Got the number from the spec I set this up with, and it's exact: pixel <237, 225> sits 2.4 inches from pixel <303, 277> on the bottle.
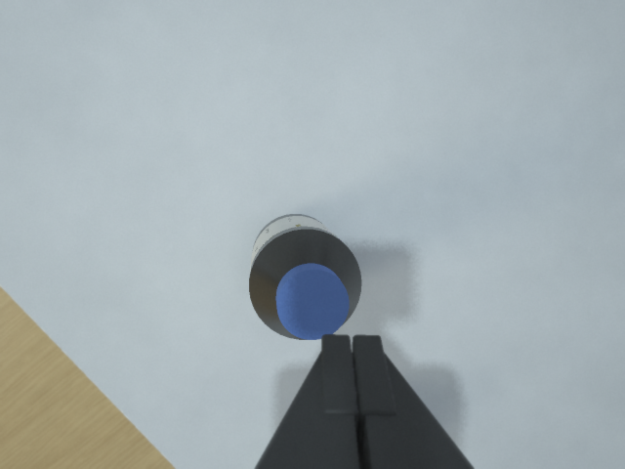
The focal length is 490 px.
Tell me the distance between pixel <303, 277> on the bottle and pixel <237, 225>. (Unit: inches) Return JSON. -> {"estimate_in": 2.4}
